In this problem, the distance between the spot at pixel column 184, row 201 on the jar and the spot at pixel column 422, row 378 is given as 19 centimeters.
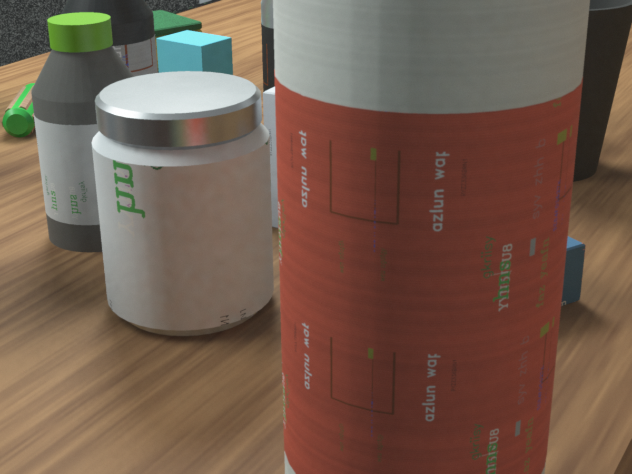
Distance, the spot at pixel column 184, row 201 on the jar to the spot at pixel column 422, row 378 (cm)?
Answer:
19 cm.
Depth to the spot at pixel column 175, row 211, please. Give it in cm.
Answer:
42.4 cm.
